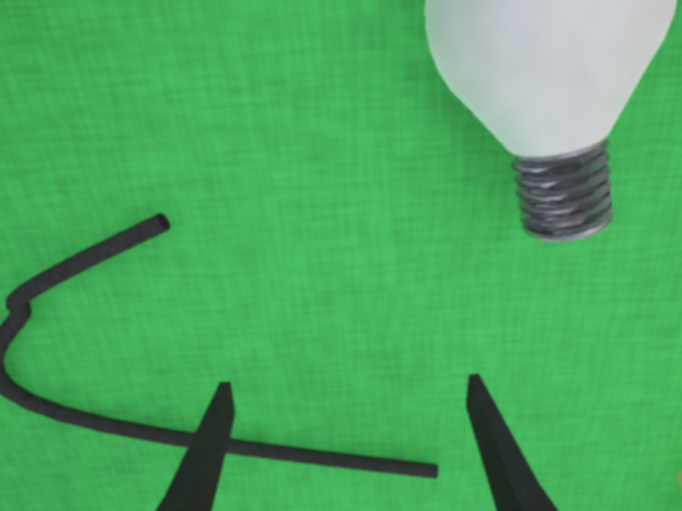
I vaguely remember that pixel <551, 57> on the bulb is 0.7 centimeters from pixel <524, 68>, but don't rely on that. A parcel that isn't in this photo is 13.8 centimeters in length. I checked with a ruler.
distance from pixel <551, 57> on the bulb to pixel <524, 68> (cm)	0.6
